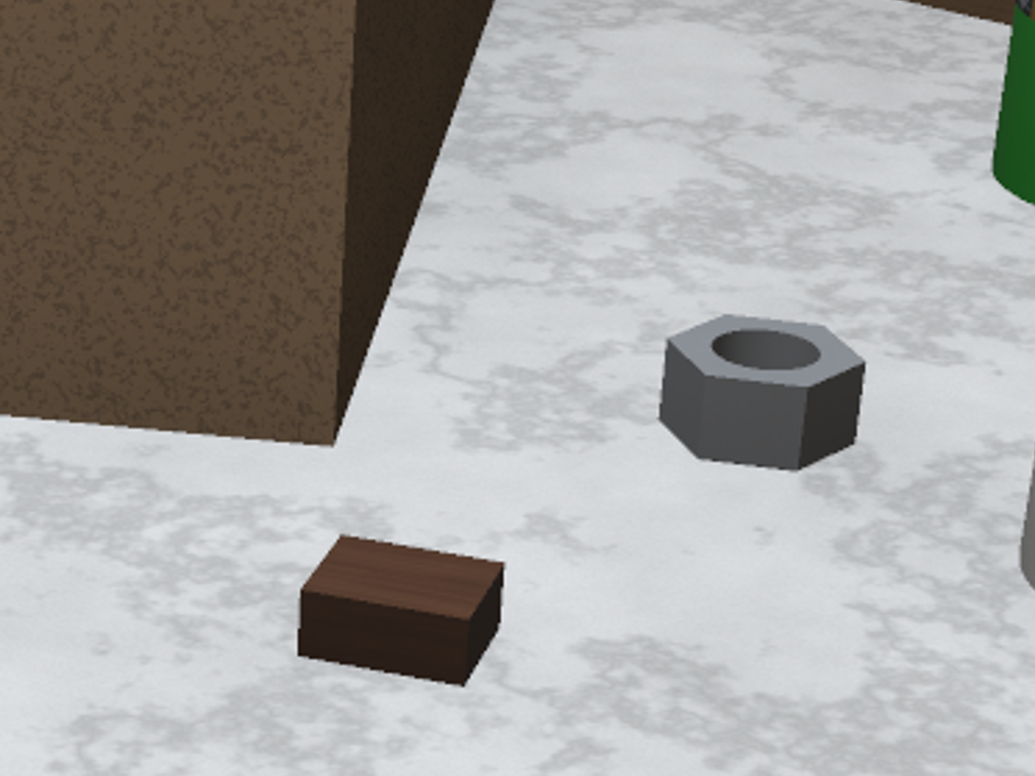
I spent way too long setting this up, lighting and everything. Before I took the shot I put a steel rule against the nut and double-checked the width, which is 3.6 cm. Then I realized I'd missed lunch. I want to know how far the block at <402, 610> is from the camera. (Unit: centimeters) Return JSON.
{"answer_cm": 51}
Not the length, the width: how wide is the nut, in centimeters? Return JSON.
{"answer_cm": 3.6}
